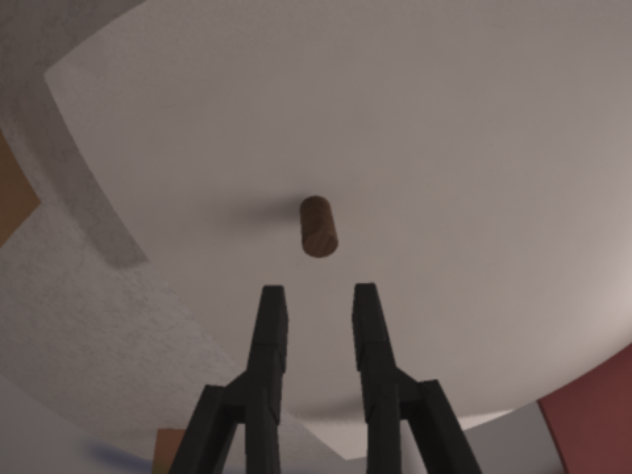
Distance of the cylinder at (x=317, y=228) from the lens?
7.3 in.
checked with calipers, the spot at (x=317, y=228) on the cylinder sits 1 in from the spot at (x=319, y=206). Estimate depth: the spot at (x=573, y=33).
5.4 in.
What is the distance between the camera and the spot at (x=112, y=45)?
5.2 in.
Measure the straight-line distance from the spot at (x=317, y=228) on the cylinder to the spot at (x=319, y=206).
1 in.
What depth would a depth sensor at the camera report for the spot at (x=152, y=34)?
5.3 in.
